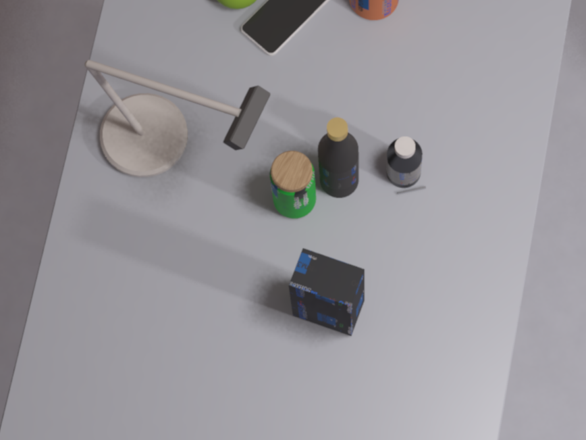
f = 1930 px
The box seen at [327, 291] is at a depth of 2.73m.
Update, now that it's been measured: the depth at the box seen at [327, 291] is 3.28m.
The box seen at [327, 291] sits 3.28m from the camera.
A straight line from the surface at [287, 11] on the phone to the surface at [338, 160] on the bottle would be 0.41m long.
